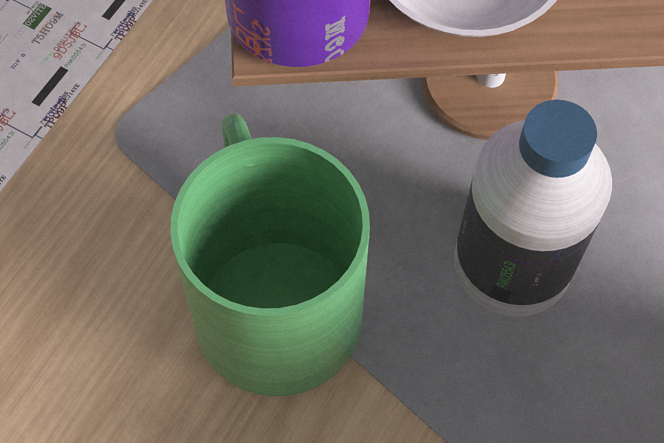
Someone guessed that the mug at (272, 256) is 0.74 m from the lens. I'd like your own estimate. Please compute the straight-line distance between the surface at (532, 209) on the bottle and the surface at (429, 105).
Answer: about 0.152 m
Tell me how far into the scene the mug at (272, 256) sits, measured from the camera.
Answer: about 0.577 m
